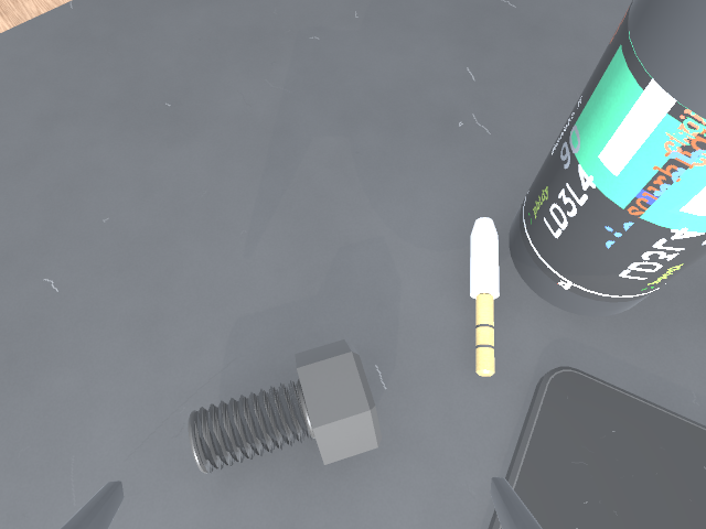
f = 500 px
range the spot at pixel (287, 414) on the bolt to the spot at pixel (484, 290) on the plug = 3.3 inches
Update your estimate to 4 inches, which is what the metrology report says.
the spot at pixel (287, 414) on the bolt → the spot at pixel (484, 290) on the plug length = 4 inches
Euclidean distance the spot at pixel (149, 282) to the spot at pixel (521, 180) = 7.7 inches
